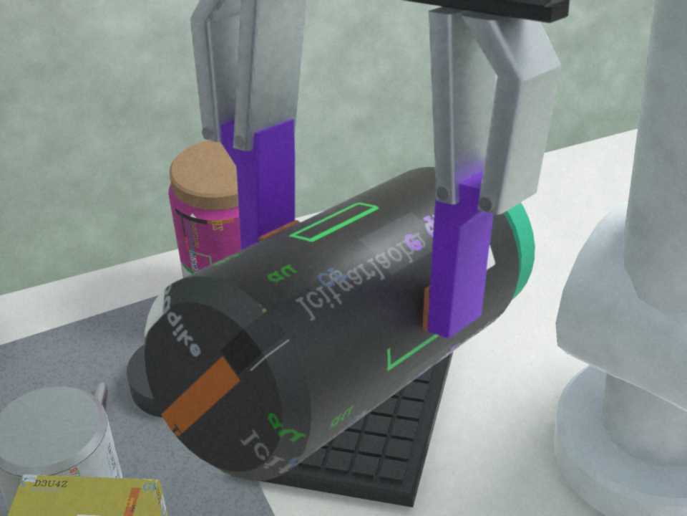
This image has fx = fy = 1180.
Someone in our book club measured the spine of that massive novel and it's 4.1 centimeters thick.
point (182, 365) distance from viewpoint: 36 centimeters.
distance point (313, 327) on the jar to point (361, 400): 3 centimeters.
